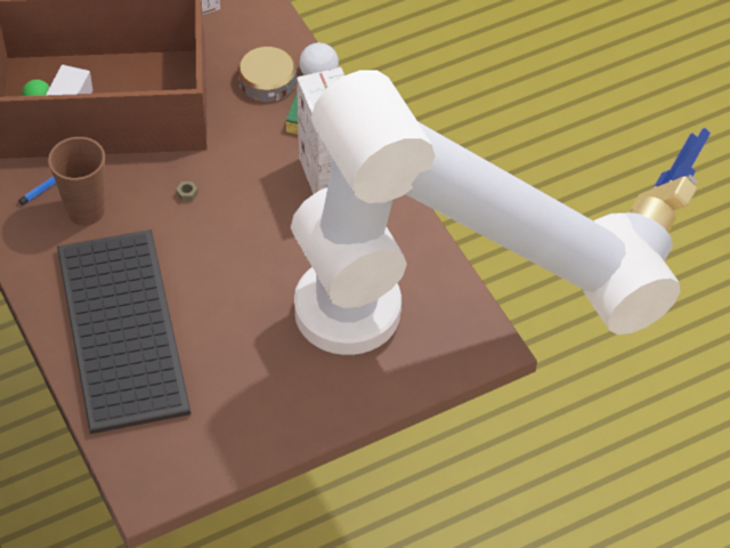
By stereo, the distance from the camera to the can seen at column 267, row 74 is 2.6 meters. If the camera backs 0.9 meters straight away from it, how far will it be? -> 3.5 meters
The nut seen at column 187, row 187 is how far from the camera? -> 2.51 meters
